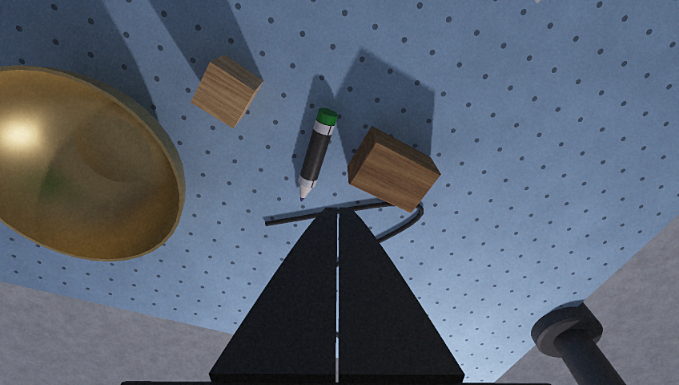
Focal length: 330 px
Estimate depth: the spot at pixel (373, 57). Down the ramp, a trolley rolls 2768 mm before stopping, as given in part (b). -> 291 mm, roughly.
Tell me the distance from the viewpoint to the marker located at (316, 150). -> Approximately 315 mm.
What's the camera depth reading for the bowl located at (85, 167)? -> It's roughly 336 mm from the lens.
